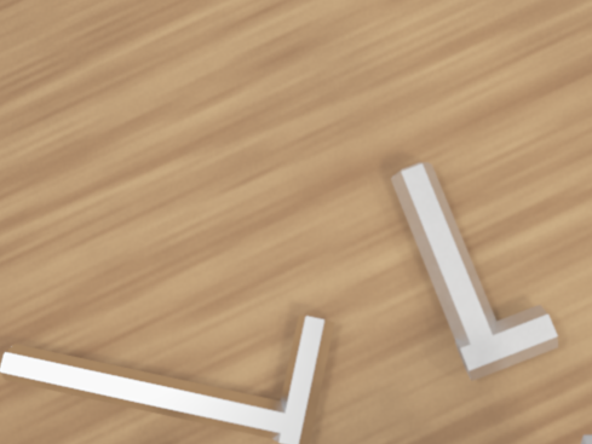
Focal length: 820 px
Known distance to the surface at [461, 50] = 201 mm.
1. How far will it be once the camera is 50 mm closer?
151 mm.
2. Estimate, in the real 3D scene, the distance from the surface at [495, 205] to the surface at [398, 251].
26 mm.
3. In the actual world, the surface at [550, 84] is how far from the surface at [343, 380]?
88 mm.
